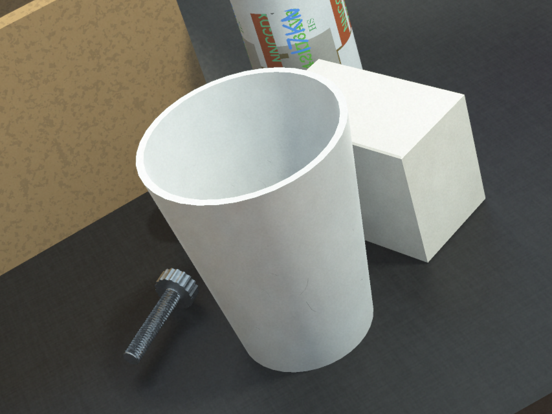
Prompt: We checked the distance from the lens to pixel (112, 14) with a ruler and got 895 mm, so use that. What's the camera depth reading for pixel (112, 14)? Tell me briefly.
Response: The camera is separated from pixel (112, 14) by 895 mm.

